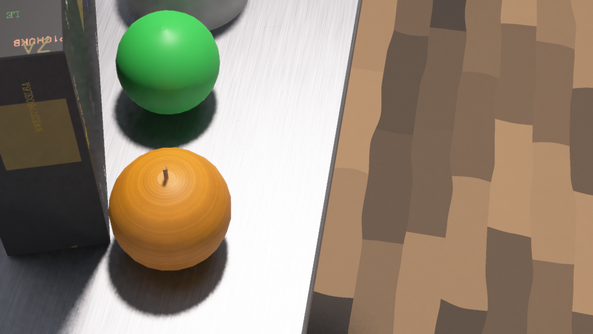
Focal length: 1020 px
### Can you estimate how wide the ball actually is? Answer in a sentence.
It's about 6.5 cm across.

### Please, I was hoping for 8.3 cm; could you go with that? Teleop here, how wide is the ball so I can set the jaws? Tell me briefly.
6.5 cm wide.

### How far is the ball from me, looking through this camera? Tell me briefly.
62.4 cm, roughly.

